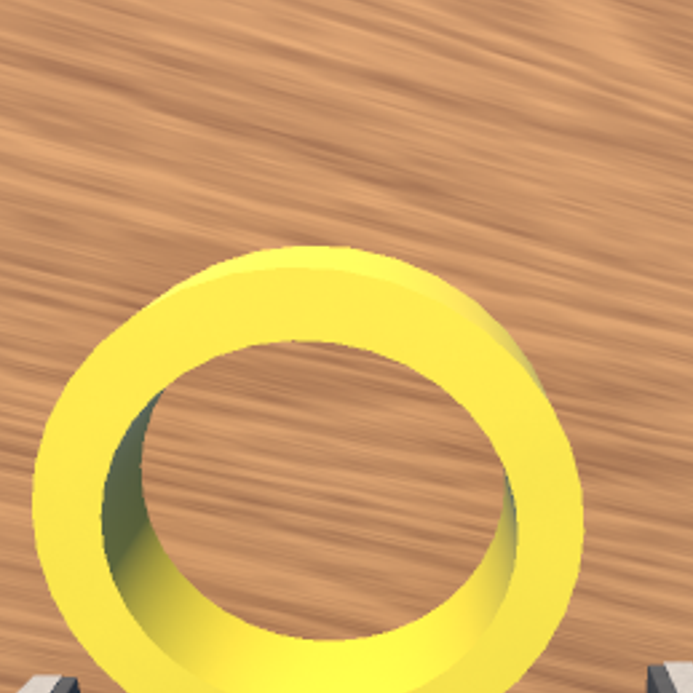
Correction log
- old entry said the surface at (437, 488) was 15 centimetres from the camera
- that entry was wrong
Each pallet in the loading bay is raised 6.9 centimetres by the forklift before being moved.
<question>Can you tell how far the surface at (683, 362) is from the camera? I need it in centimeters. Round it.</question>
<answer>16 centimetres, roughly.</answer>
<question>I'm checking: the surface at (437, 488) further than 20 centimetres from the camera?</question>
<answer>No</answer>
